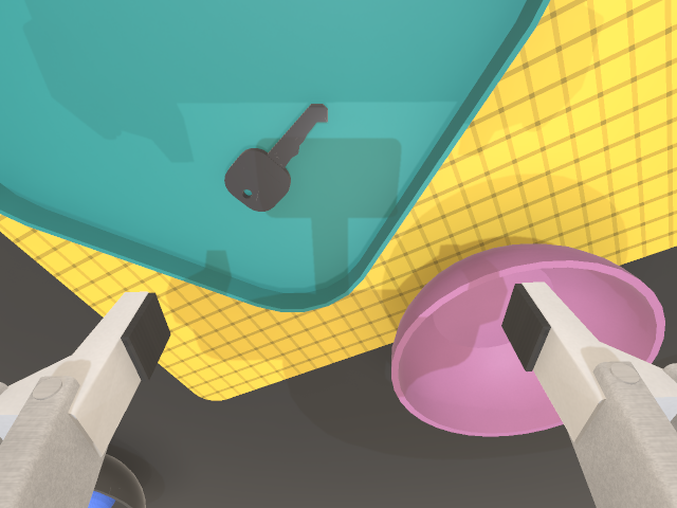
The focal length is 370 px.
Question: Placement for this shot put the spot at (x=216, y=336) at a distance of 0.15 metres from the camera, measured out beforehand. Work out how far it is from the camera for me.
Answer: 0.15 metres

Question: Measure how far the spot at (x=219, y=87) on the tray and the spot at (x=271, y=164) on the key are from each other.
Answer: Roughly 0.023 metres

